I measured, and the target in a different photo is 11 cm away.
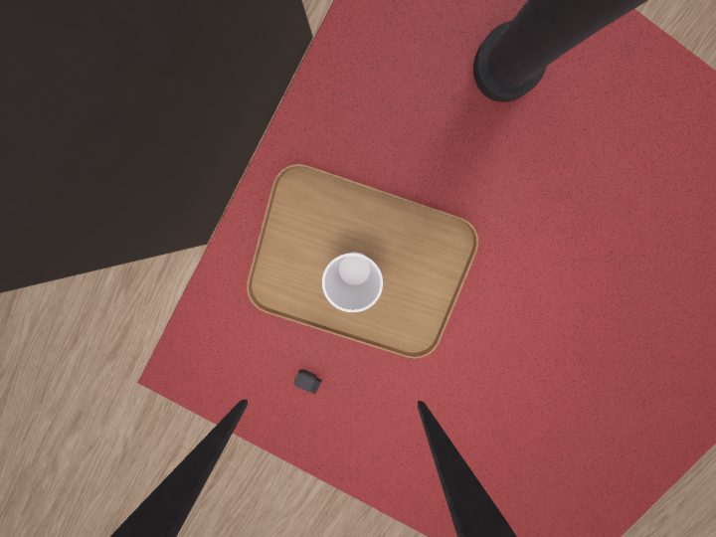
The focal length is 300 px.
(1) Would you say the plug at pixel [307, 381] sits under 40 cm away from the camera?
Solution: No
